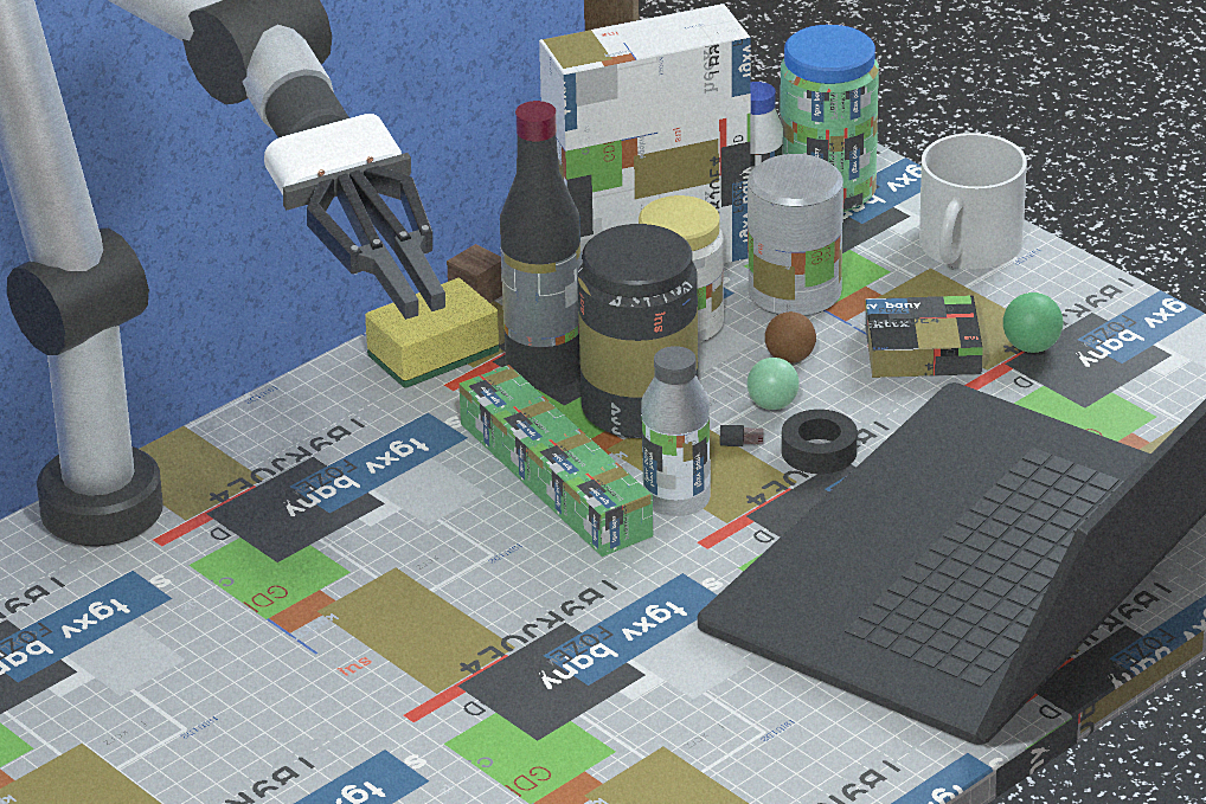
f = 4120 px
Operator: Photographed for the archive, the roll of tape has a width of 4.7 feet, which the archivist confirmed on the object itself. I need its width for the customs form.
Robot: I think there's been a mix-up: it looks like 0.2 feet, not 4.7 feet.
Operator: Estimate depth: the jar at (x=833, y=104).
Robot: 10.8 feet
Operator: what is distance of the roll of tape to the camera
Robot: 10 feet
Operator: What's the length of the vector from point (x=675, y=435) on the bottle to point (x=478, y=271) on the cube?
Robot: 1.1 feet
